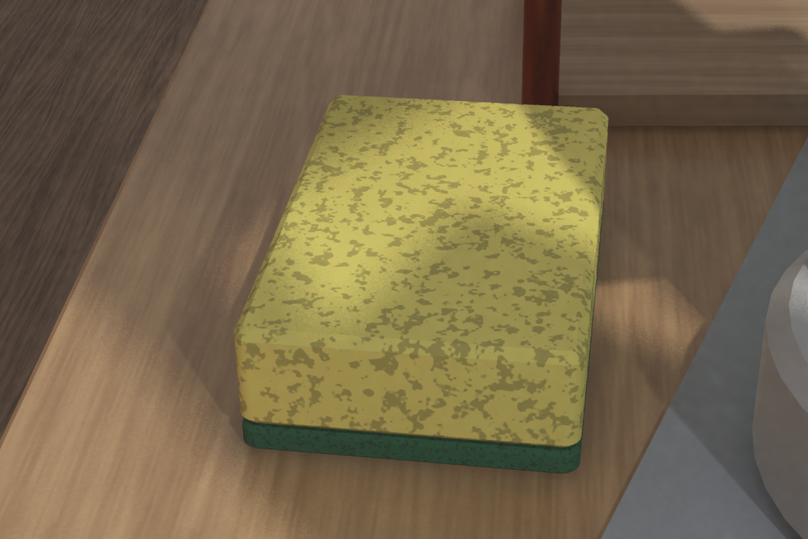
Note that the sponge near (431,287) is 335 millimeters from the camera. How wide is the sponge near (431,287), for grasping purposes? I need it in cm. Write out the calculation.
Depth = 33.5 cm (from the question)
Opposite edges: (262, 264), (595, 292)
Size in pixels = √((595 − 262)² + (292 − 264)²) = 334 px
Focal length ≈ 1600 px
Physical size = depth × size in pixels / focal length = 33.5 × 334 / 1600 = 7.0 cm
